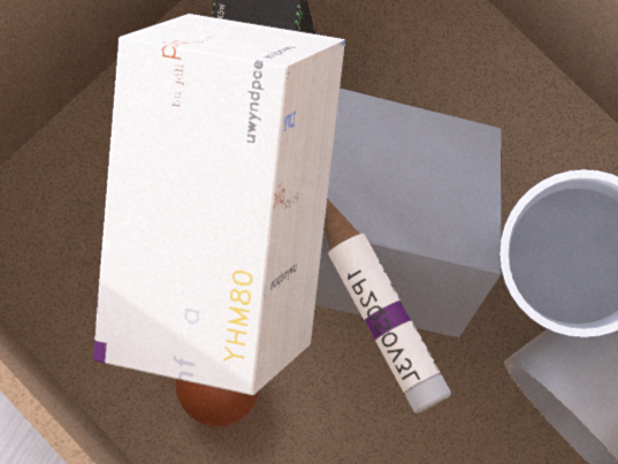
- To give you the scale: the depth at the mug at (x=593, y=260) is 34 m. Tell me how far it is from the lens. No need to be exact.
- 34 m can't be right. It looks like about 34 in.
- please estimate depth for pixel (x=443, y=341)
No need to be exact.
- about 38 in
